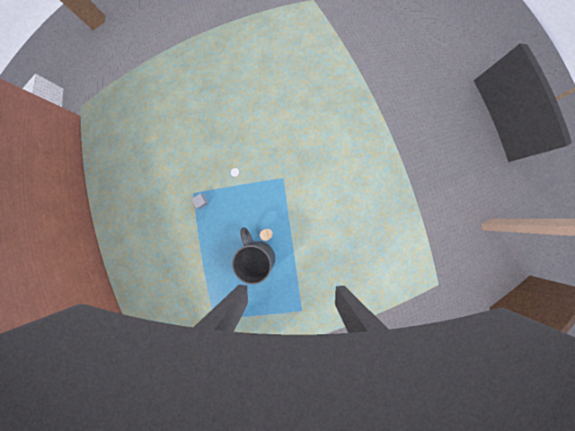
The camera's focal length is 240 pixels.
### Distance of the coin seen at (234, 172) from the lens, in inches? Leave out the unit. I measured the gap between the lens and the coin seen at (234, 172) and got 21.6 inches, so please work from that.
21.6

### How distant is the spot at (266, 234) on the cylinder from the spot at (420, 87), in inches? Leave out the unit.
63.2

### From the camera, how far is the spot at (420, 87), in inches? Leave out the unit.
53.9

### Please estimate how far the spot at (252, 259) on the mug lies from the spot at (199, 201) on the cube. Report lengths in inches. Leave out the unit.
7

